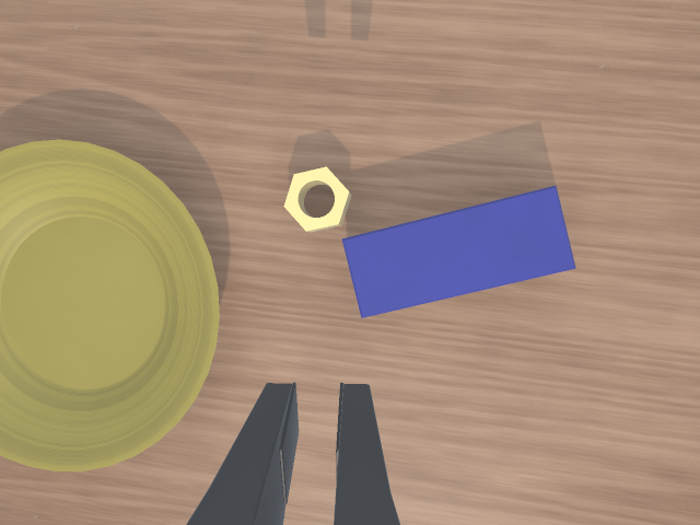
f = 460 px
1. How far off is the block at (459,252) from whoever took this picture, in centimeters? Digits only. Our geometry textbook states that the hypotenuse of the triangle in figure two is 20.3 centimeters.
18.8
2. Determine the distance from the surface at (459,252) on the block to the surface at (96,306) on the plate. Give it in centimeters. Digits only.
17.3
